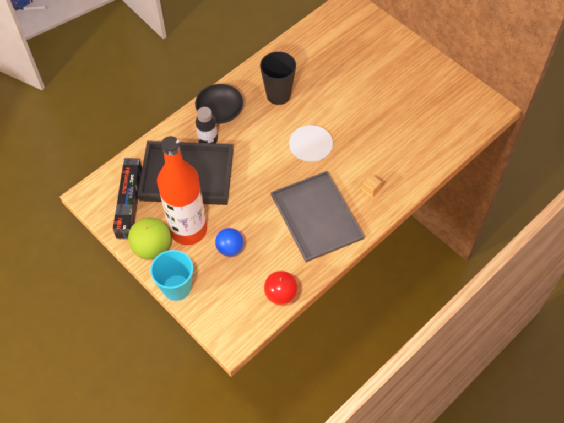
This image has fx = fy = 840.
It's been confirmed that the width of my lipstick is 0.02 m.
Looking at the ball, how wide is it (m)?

About 0.06 m

